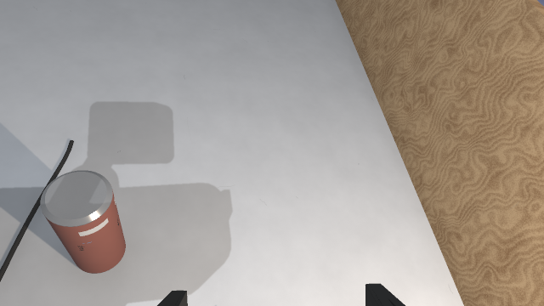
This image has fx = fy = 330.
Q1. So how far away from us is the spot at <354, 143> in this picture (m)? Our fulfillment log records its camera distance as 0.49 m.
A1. 0.49

